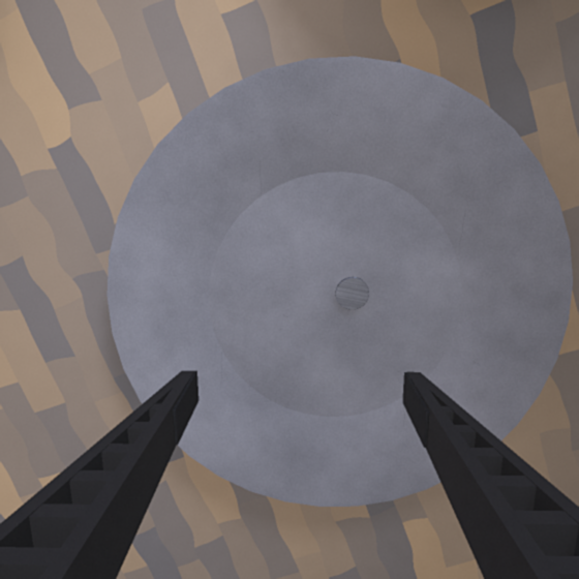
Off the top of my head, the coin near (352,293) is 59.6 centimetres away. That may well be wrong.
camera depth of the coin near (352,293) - 24.5 centimetres
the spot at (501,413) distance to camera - 24.9 centimetres
